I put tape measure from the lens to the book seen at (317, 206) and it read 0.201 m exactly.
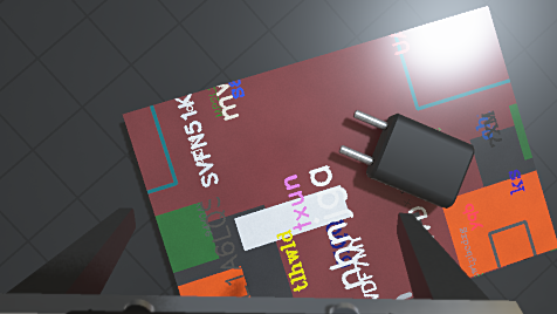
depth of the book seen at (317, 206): 0.201 m
